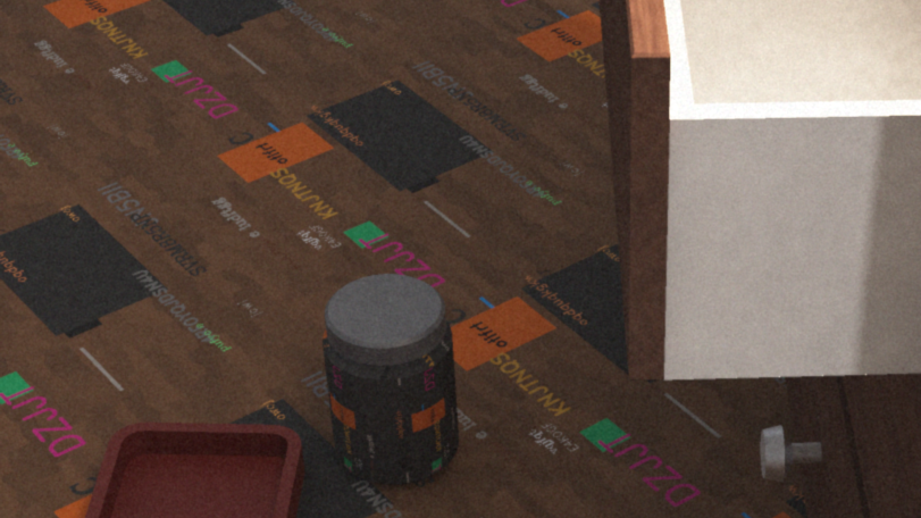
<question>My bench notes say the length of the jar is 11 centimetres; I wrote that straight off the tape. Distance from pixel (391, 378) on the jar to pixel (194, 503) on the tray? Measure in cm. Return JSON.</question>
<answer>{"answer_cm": 13.1}</answer>
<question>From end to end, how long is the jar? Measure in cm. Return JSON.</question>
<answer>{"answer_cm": 11}</answer>
